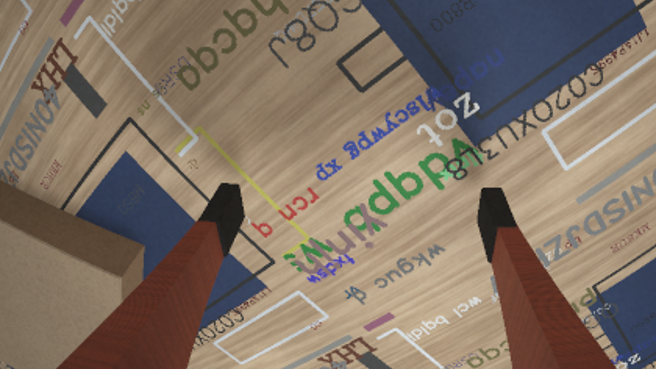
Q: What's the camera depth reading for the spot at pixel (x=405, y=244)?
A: About 0.192 metres.
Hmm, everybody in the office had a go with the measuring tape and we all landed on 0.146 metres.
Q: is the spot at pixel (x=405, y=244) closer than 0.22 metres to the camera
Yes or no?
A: Yes.
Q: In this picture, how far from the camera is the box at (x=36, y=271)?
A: About 0.15 metres.
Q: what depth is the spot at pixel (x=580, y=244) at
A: About 0.138 metres.
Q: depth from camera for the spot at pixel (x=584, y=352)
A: About 0.059 metres.
